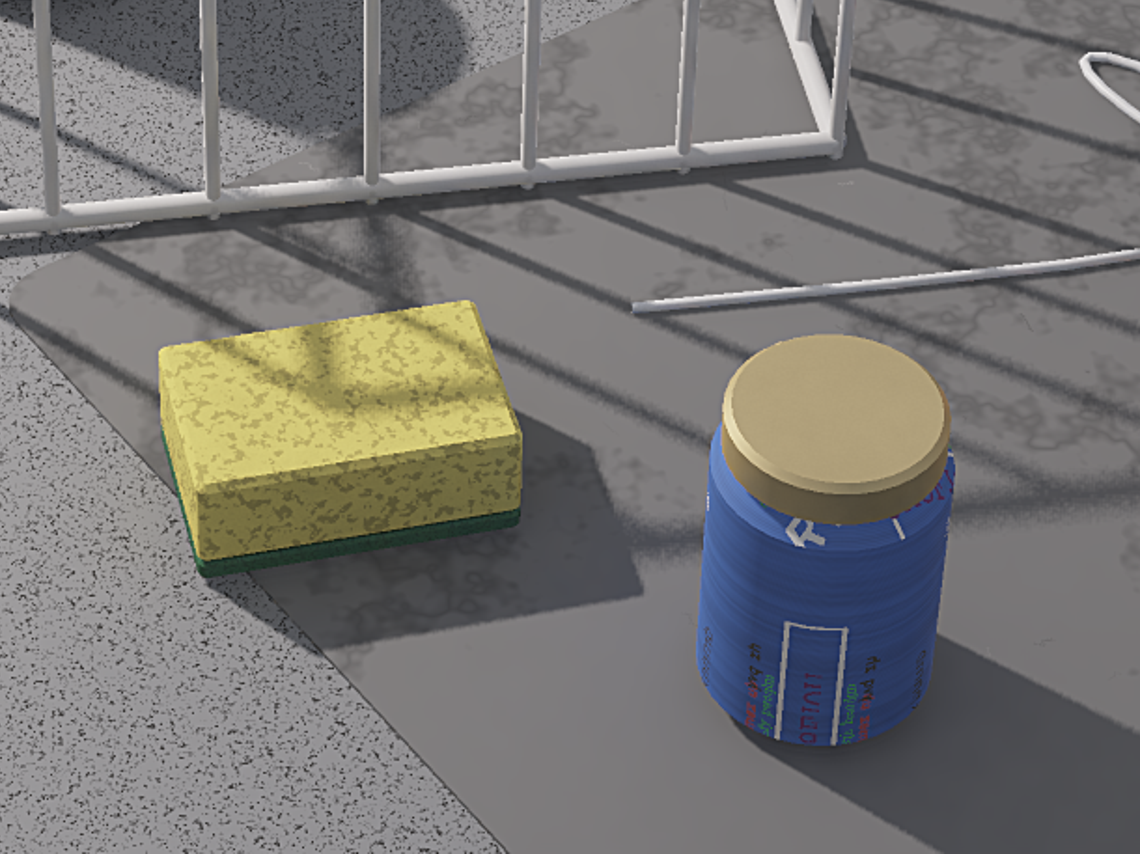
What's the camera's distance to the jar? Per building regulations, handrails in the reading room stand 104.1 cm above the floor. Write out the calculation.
Physical size ≈ 11.1 cm
Opposite edges: (799, 743), (847, 336)
Size in the image = √((847 - 799)² + (743 - 336)²) = 410 px
Focal length ≈ 4390 px
Distance = focal length × physical size / size in the image = 4390 × 11.1 / 410 = 118.9 cm
